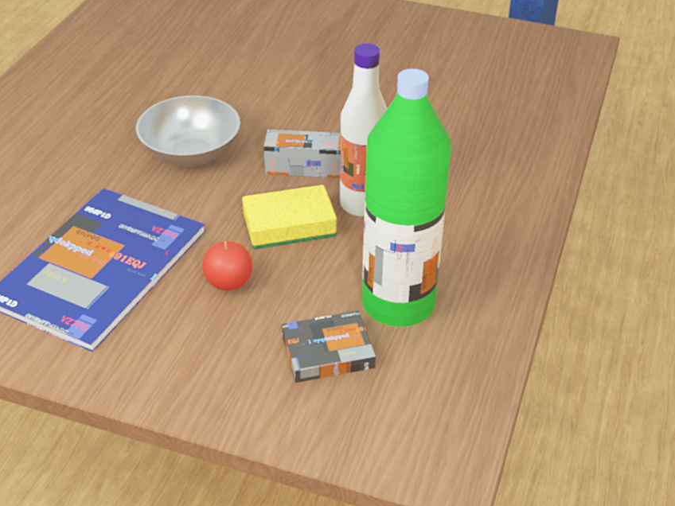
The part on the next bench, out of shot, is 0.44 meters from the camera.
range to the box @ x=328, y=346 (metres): 1.112
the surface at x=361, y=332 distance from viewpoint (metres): 1.128
